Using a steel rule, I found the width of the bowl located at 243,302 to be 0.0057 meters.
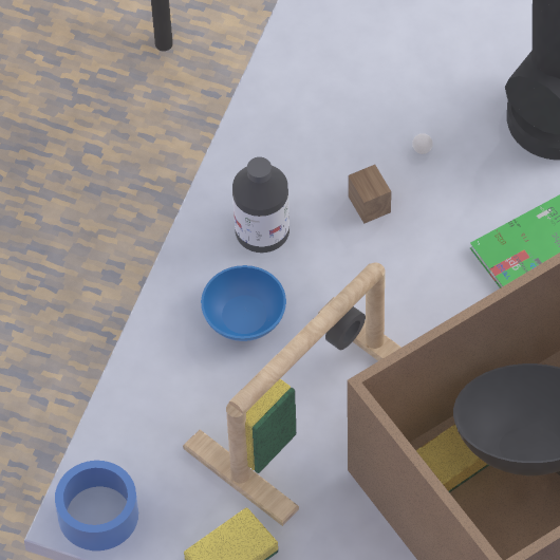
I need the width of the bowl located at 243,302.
Roughly 0.1 meters. The 0.0057 meters figure must have the wrong number or unit.
